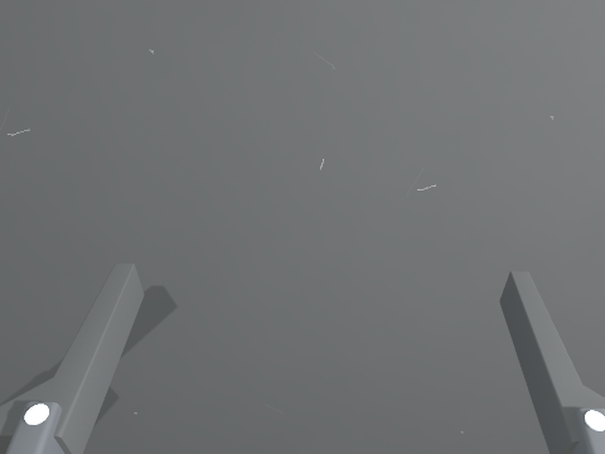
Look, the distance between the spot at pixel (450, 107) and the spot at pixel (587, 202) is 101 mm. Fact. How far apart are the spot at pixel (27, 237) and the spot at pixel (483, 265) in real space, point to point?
approximately 250 mm
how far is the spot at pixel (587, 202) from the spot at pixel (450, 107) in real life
101 mm
